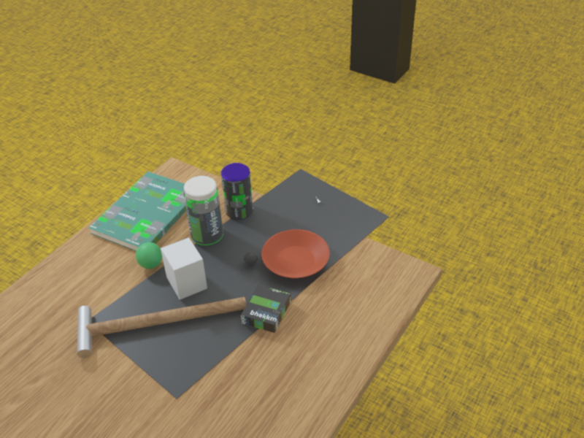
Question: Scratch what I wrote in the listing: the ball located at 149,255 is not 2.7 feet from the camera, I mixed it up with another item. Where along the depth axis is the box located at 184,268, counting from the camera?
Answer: approx. 4.6 feet

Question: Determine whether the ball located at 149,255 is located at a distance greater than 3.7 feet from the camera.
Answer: yes

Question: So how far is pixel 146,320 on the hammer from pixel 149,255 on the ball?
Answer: approx. 0.5 feet

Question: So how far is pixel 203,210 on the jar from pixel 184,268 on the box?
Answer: approx. 0.5 feet

